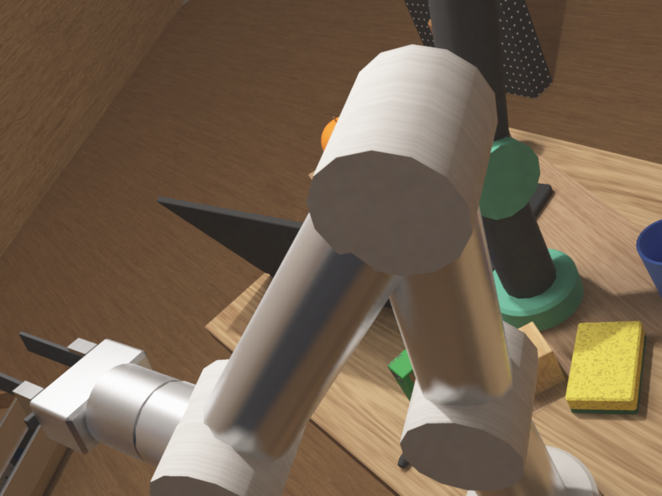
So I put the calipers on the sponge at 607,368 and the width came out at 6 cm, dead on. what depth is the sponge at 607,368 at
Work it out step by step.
Real size = 6.0 cm (your figure)
Endpoints: (571, 363), (642, 370)
Size in the image = √((642 − 571)² + (370 − 363)²) = 71 px
Focal length ≈ 810 px
Depth = focal length × real size / size in the image = 810 × 6.0 / 71 = 68.5 cm
